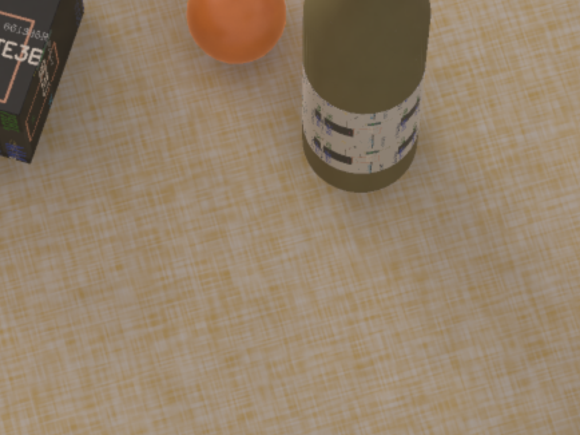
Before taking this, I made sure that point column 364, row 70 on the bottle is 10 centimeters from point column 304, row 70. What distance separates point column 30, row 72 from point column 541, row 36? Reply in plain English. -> 42 centimeters
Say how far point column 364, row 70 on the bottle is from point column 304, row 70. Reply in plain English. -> That's given as 10 centimeters.
